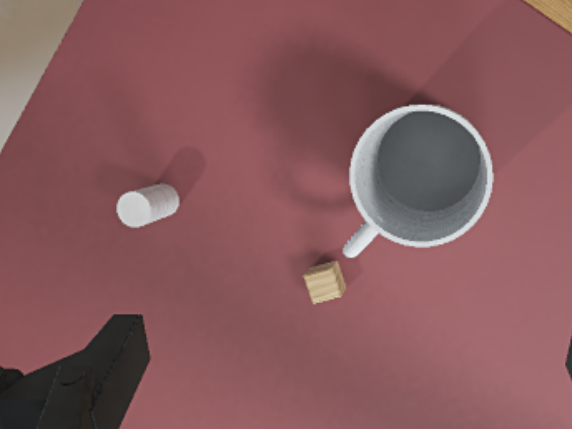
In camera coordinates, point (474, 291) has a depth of 44.4 centimeters.
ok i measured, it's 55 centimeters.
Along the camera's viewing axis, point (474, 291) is 55 centimeters out.
